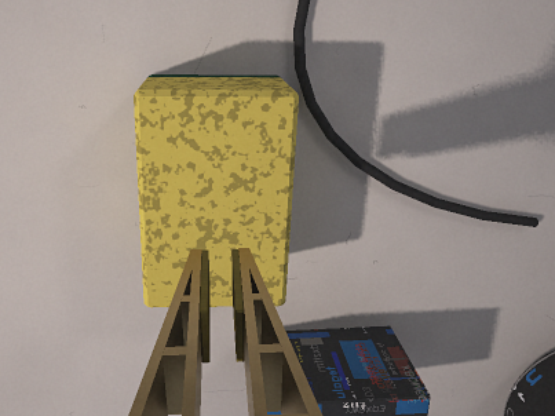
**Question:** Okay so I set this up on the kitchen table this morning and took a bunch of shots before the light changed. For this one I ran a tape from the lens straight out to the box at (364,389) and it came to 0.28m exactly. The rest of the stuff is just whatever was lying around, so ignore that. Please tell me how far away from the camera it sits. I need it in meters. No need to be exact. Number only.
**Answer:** 0.28

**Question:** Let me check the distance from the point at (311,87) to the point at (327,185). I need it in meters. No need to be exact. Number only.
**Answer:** 0.06

